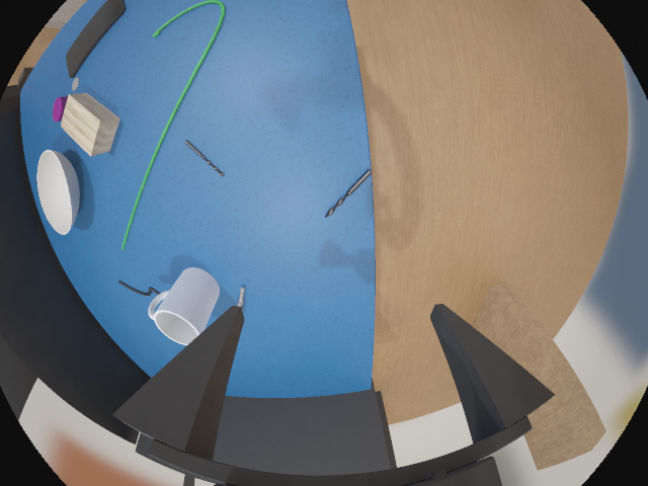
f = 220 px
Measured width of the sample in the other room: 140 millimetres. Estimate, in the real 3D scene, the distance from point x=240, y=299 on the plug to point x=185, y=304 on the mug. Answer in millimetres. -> About 90mm.
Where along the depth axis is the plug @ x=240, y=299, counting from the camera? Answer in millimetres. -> About 304mm.
